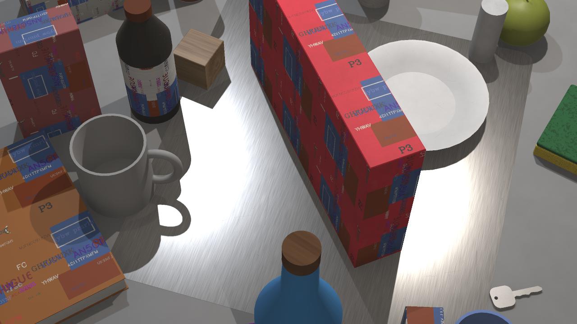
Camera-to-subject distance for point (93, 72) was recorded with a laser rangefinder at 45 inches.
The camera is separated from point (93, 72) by 45 inches.
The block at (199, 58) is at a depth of 43 inches.
